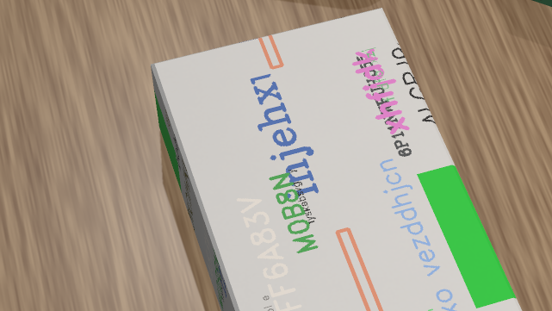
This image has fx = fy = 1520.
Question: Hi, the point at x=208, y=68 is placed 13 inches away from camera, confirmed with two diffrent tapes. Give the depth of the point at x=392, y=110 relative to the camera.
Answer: 13 inches

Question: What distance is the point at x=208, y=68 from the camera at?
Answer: 13 inches

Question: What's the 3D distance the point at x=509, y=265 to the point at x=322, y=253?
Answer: 2 inches

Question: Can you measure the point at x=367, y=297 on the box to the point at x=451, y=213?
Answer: 1 inch

